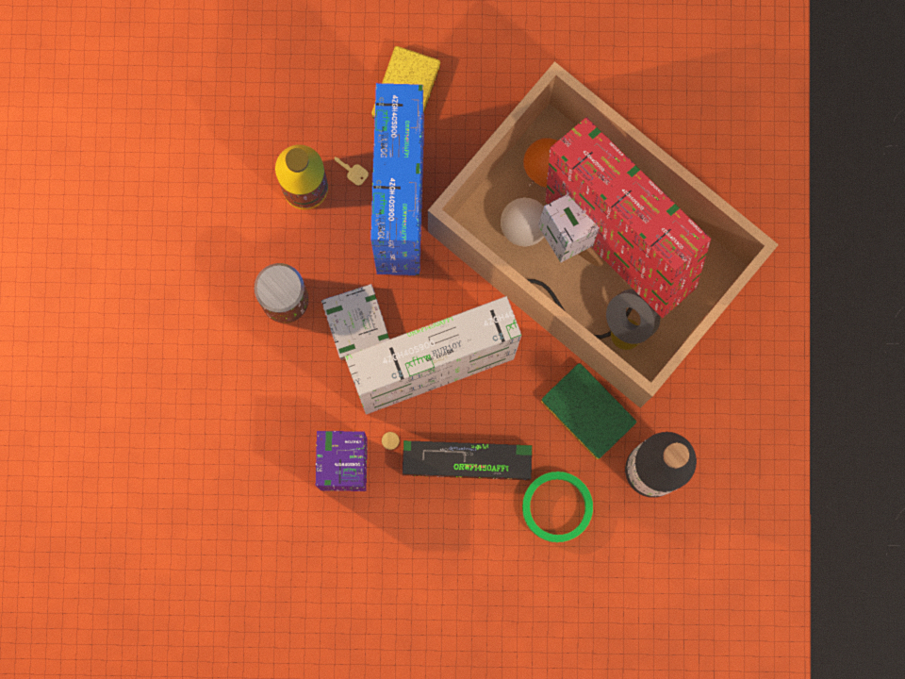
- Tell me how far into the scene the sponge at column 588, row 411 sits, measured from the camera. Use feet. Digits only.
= 9.8
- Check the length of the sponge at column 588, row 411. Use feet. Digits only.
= 0.4
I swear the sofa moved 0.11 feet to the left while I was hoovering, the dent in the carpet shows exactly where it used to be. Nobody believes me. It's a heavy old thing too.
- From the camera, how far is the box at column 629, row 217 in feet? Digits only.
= 9.1
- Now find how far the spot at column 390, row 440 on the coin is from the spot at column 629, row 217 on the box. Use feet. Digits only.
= 1.6
